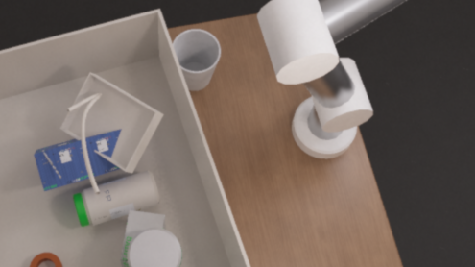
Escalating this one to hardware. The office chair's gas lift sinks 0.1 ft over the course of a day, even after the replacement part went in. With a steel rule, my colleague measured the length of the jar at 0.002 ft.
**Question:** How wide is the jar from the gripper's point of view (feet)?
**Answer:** 0.2 ft.

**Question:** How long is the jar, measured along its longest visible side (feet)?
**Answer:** 0.002 ft can't be right. It looks like about 0.5 ft.

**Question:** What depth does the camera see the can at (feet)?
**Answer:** 4 ft.

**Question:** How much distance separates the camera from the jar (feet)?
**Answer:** 4.3 ft.

